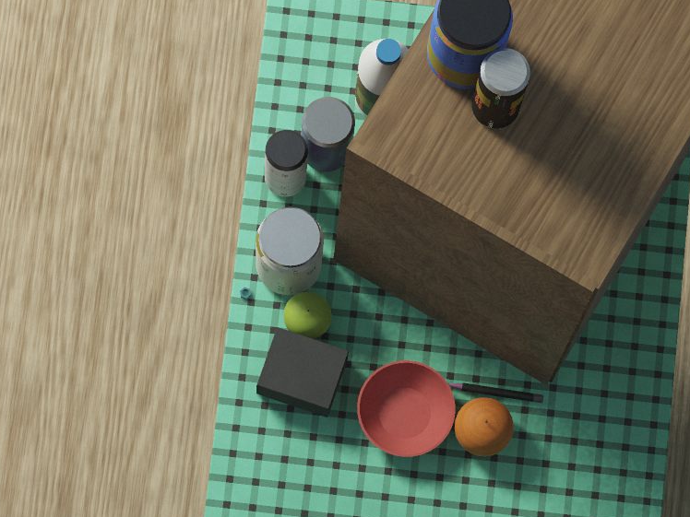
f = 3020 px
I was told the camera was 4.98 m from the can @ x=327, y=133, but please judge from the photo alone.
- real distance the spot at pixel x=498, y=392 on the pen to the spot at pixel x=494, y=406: 0.06 m
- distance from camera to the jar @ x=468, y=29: 3.2 m
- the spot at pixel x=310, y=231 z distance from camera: 3.69 m
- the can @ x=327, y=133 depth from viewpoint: 3.74 m
